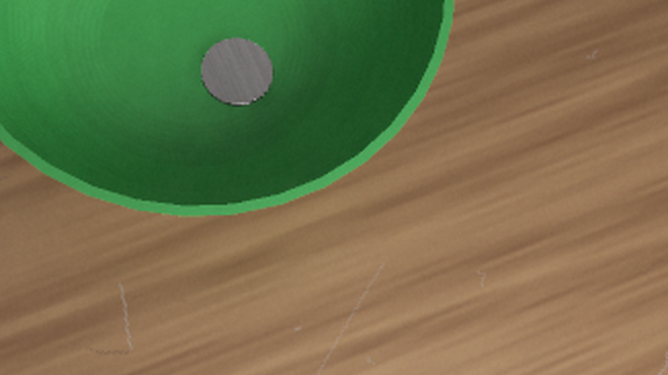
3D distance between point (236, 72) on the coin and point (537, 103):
109mm
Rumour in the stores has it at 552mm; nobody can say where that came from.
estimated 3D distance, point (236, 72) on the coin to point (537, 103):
109mm
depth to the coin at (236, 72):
327mm
